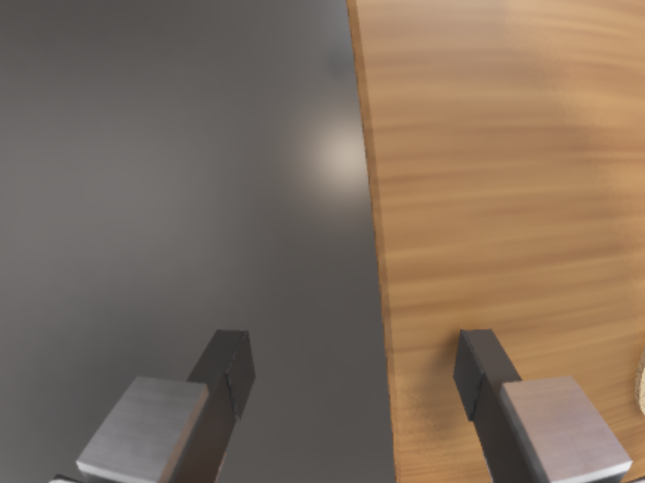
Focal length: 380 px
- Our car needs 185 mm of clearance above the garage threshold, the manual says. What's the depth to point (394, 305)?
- Looks like 103 mm.
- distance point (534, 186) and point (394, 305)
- approx 51 mm
